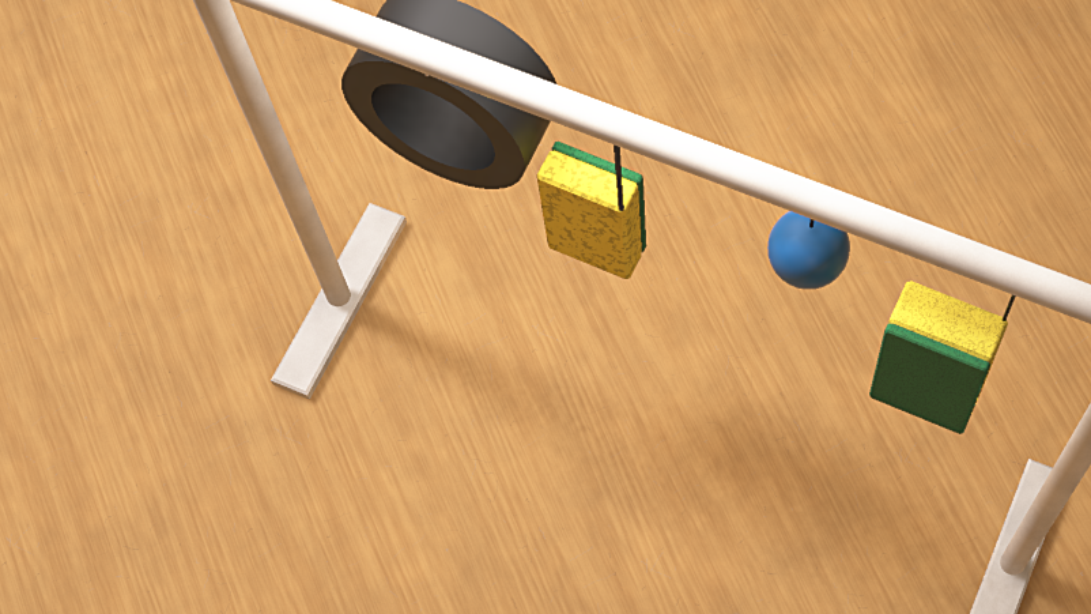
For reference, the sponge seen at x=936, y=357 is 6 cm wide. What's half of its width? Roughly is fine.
3 cm

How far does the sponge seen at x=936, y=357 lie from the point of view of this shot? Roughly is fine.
92 cm

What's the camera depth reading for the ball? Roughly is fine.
91 cm

